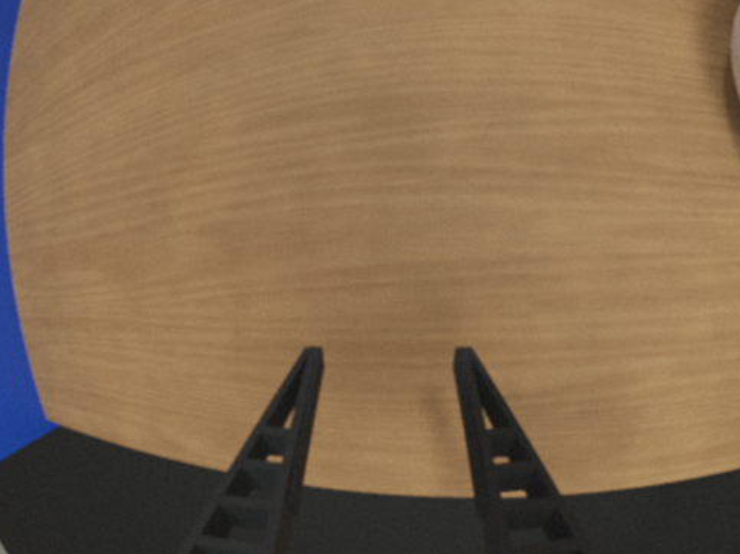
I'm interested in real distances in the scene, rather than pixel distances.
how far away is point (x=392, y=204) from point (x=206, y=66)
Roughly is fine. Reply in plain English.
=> A straight line from point (x=206, y=66) to point (x=392, y=204) would be 12 cm long.
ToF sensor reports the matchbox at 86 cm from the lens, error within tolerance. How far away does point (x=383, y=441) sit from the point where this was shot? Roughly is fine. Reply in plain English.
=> The camera sees point (x=383, y=441) at a depth of 19 cm.
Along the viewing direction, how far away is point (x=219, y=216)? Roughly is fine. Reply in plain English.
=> The camera is separated from point (x=219, y=216) by 19 cm.
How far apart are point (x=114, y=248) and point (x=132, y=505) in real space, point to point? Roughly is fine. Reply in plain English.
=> The 3D distance between point (x=114, y=248) and point (x=132, y=505) comes to 150 cm.
